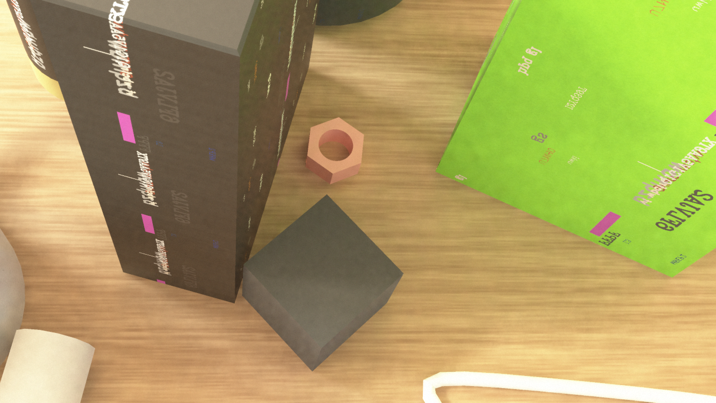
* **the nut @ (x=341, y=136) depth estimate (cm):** 35.2
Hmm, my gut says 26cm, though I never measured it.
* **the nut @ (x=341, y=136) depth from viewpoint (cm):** 35.2
